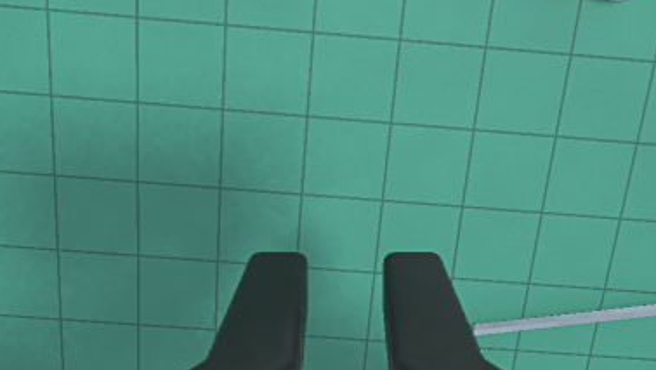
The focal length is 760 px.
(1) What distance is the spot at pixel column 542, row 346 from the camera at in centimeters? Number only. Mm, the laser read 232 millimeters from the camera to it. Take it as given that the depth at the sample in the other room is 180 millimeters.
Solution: 23.2
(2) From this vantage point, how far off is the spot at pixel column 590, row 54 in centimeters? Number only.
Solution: 19.9
